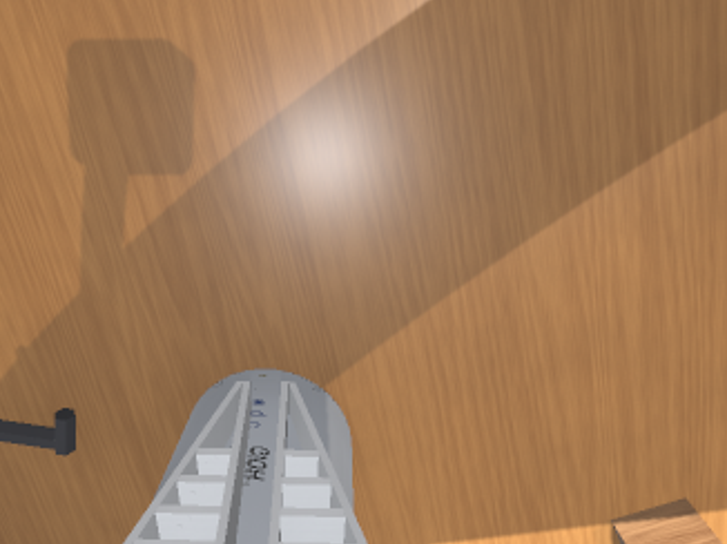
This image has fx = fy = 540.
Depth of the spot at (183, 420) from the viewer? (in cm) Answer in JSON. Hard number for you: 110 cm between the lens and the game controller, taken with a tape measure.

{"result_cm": 24.7}

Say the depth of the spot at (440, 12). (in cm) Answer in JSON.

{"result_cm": 19.2}

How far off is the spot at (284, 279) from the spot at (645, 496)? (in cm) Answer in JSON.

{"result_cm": 18.9}

